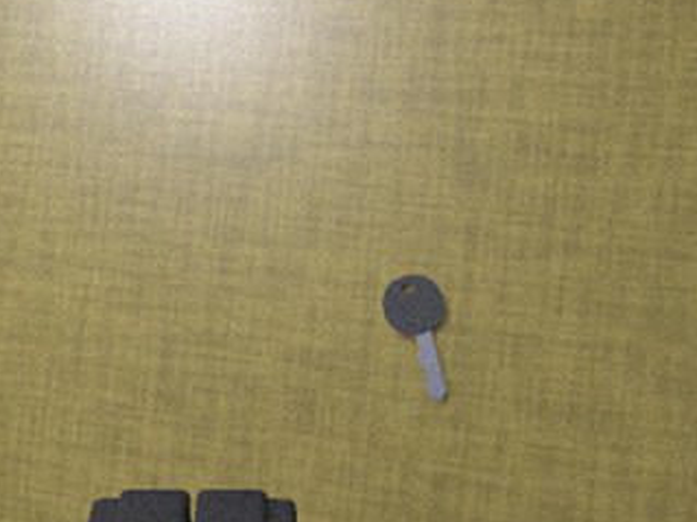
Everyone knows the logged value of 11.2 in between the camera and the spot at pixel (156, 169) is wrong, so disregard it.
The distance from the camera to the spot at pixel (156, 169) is 13.9 in.
